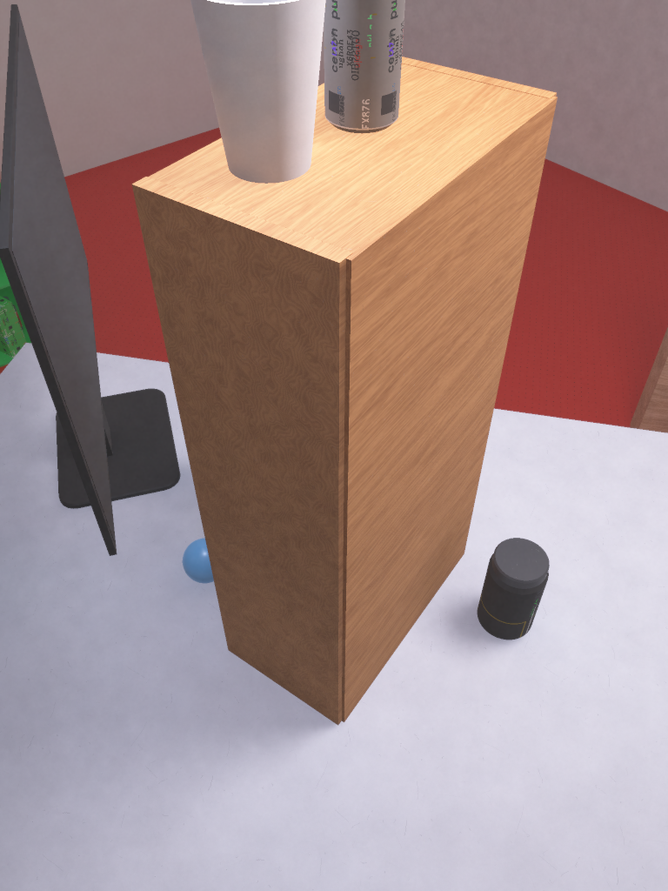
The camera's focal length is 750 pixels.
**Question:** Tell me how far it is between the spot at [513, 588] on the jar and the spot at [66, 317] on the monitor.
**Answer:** Close to 57.1 cm.

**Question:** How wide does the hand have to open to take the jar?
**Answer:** Maybe 6.3 cm.

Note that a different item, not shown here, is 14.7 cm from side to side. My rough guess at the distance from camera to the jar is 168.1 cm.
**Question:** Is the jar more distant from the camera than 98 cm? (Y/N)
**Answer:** N

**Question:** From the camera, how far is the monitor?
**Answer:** Roughly 80.9 cm from the viewpoint.

